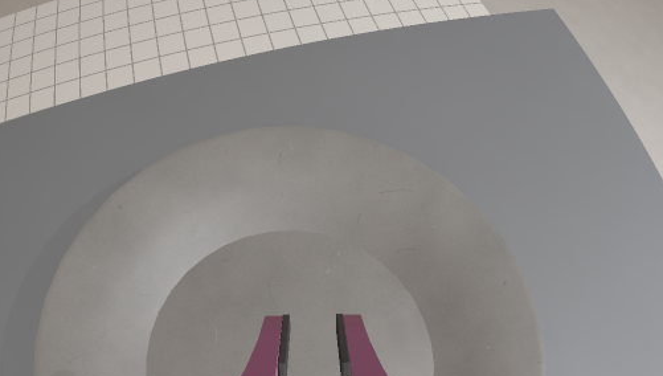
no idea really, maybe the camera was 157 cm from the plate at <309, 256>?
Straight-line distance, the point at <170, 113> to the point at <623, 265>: 26 cm.
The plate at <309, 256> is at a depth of 23 cm.
